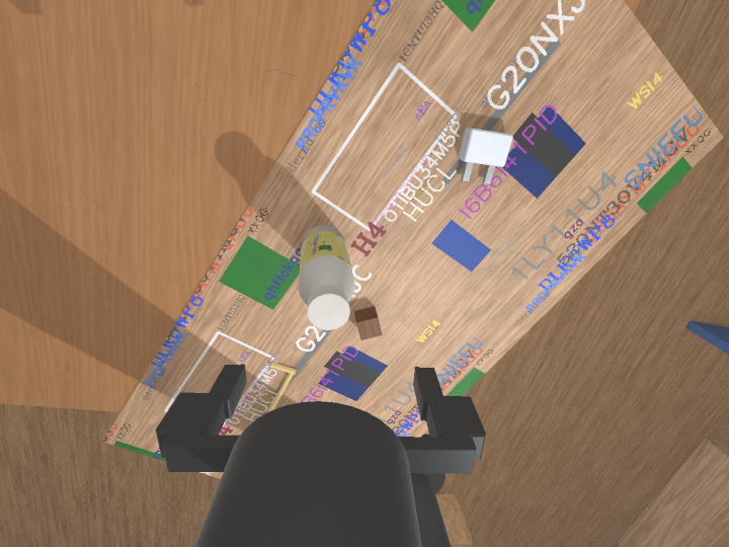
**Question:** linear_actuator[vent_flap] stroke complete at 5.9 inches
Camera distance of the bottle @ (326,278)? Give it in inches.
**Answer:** 10.8 inches

